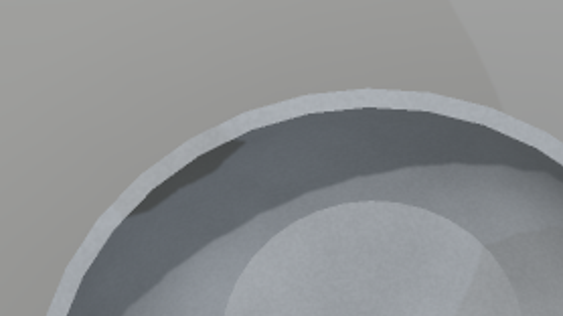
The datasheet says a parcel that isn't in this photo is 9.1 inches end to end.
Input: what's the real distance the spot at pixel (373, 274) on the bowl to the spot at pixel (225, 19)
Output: ~2.2 inches
